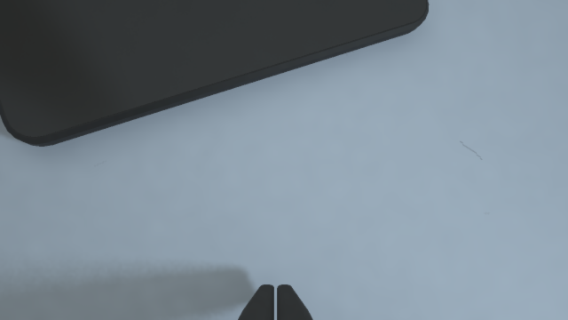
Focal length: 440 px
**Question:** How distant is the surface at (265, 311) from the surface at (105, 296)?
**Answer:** ~2.2 inches

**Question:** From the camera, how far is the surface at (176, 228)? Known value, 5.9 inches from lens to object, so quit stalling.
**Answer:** 5.9 inches

